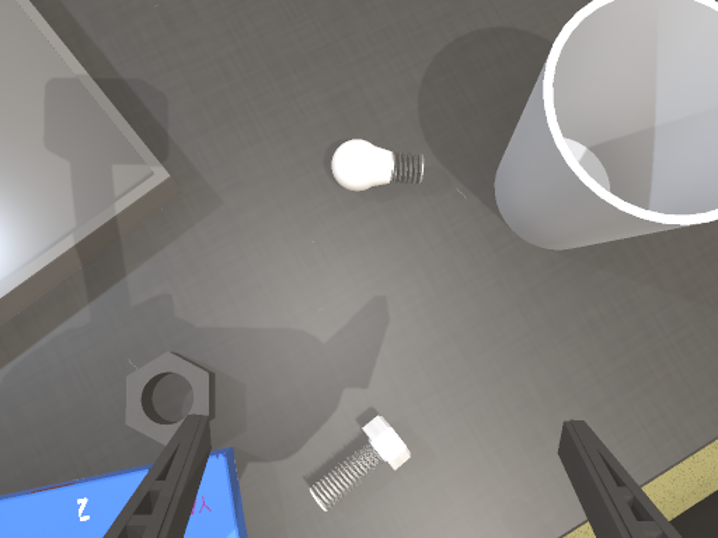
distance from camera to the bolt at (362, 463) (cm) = 25
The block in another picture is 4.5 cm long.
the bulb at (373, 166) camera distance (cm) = 26
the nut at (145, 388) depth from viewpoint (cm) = 25
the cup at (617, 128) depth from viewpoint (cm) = 27
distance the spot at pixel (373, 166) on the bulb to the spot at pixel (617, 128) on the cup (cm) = 11
